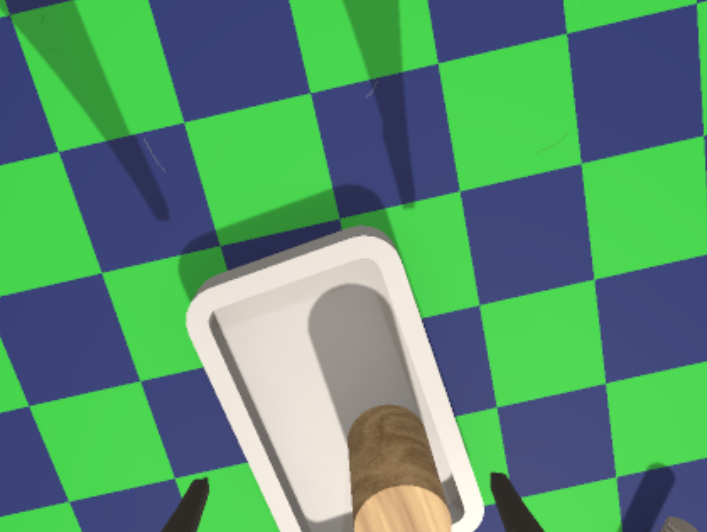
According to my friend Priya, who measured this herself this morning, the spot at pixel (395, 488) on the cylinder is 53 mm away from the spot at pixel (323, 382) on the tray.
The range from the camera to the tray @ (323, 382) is 227 mm.
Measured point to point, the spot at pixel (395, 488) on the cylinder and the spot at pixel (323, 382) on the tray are 53 mm apart.
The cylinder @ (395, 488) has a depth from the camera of 184 mm.
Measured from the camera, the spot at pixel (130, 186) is 210 mm away.
